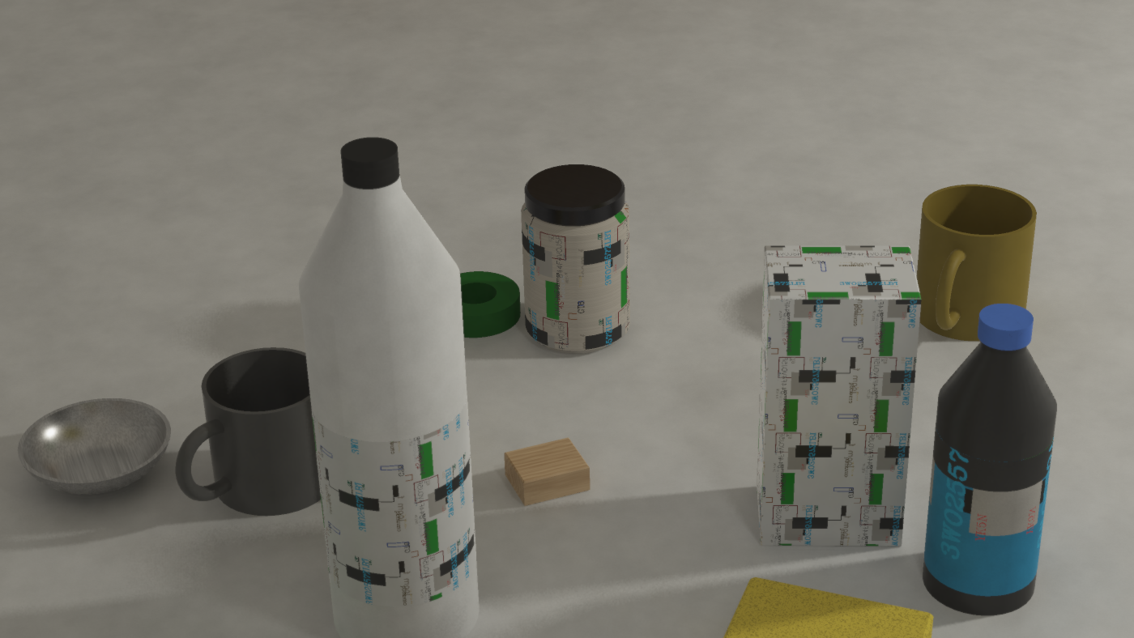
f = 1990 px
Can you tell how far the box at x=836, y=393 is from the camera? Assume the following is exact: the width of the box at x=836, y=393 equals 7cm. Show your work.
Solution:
Actual span = 7.0 cm, as given
Edges: (760, 393), (913, 398)
Span in pixels = √((913 - 760)² + (398 - 393)²) = 153 px
Depth = focal length × actual span / span in pixels = 1990 × 7.0 / 153 = 91.0 cm
